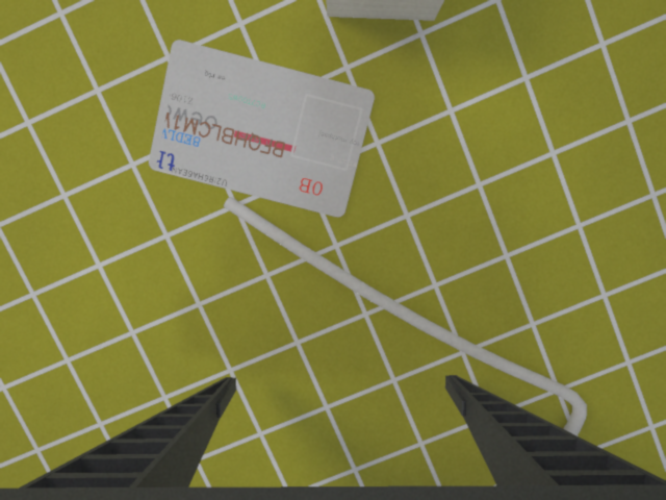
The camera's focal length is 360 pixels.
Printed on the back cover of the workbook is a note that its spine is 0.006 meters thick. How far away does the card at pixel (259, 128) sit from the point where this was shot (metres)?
It's about 0.152 meters away.
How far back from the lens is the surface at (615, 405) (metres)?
Around 0.164 meters.
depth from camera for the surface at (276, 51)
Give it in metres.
It's 0.15 meters away.
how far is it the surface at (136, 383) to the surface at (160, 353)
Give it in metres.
About 0.018 meters apart.
